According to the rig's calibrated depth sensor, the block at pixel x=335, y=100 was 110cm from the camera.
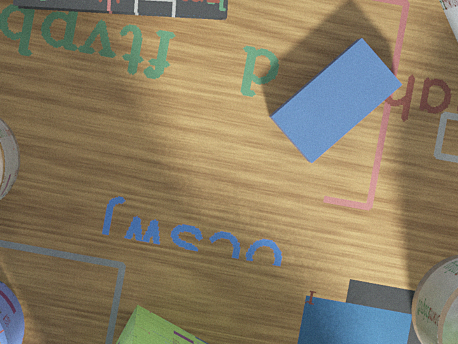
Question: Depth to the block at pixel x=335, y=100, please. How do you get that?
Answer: Depth ≈ 110.0 cm (from the question)
No estimate is needed, so the answer is 110.0 cm.
